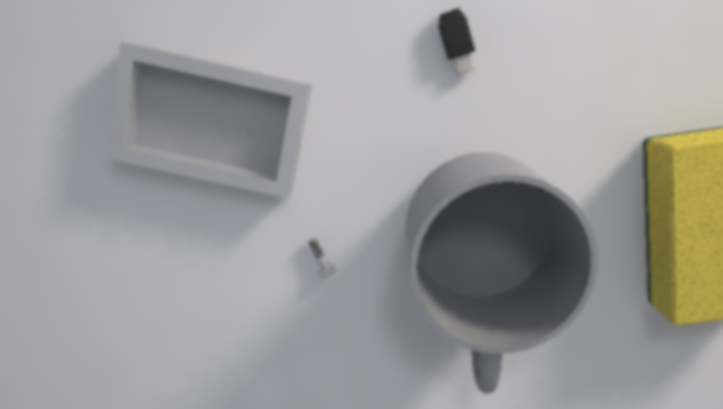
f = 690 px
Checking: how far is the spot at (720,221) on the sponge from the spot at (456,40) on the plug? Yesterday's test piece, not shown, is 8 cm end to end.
16.7 cm.
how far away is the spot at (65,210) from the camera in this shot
41 cm.
